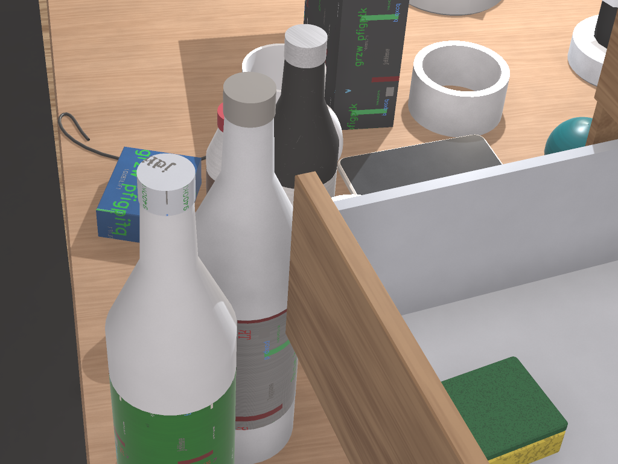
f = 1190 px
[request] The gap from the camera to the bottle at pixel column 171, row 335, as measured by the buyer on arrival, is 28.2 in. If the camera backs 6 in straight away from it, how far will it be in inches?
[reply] That would be 34.2 in.
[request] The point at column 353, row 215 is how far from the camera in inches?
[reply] That's 29.2 in.
